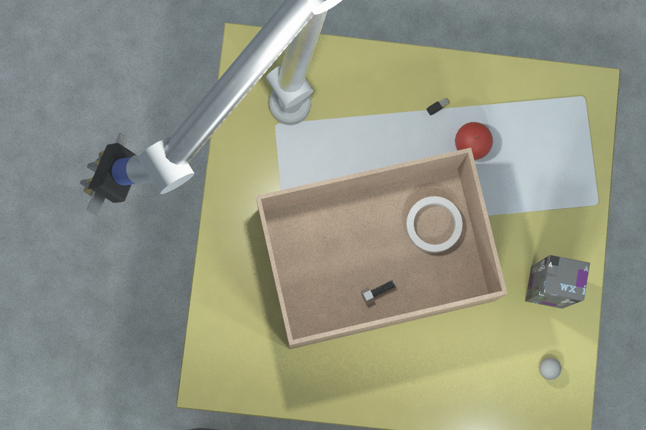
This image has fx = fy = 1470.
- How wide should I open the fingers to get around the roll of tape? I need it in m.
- 0.1 m.
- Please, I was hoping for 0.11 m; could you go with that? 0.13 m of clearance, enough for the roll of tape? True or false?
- True.
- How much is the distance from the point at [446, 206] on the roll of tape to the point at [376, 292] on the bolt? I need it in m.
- 0.2 m.
